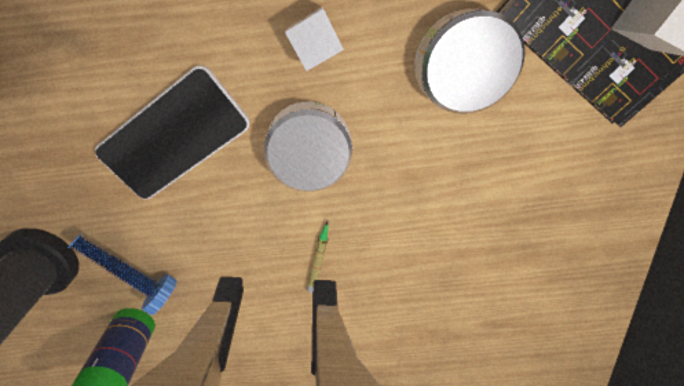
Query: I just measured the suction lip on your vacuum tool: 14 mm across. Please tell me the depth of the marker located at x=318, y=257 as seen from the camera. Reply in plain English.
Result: Maybe 434 mm.
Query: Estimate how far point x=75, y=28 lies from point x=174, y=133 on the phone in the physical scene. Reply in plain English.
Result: Around 123 mm.
